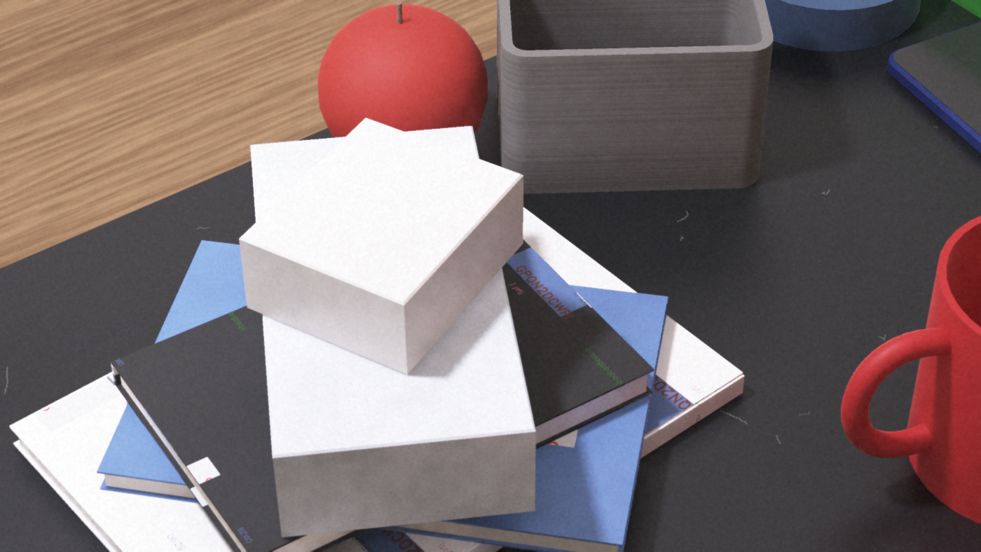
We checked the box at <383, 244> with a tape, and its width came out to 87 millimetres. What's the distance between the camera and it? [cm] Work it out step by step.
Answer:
Physical span = 8.7 cm (from the question)
Opposite edges: (282, 198), (486, 283)
Span in the image = sqrt((486 - 282)^2 + (283 - 198)^2) = 221 px
Focal length: about 2000 px
Depth = focal length * physical span / span in the image = 2000 * 8.7 / 221 = 78.7 cm
